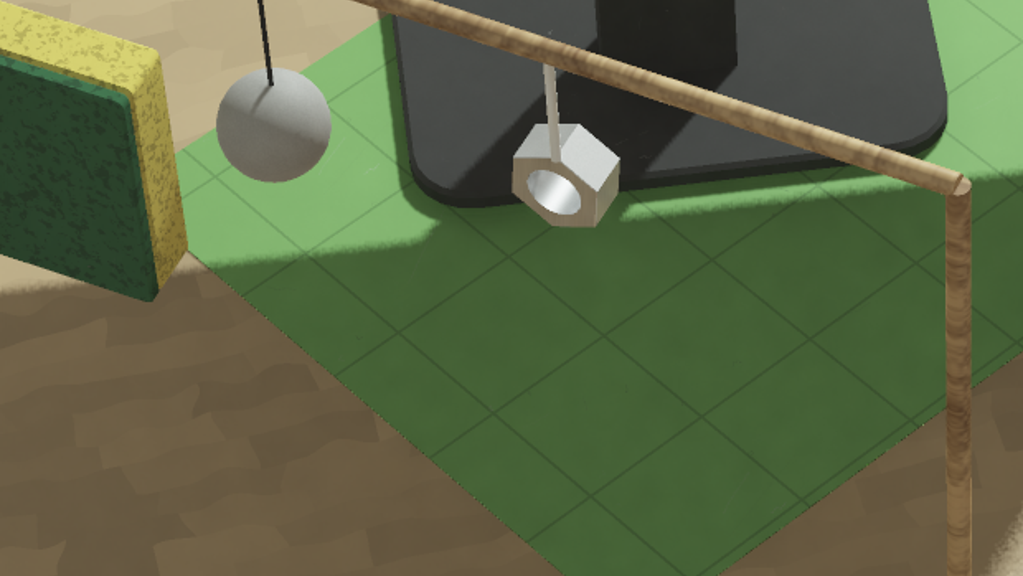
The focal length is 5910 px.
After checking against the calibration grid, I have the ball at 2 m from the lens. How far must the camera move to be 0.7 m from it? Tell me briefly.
That would be 1.3 m.

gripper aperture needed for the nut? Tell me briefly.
The nut measures 0.04 m across.

